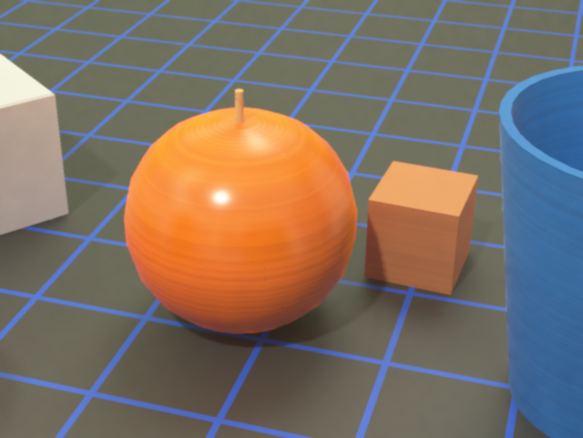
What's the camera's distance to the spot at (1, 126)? 361 millimeters
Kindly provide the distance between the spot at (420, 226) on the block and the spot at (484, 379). 57 millimeters
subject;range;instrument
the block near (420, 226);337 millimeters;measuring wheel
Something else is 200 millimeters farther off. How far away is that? 537 millimeters
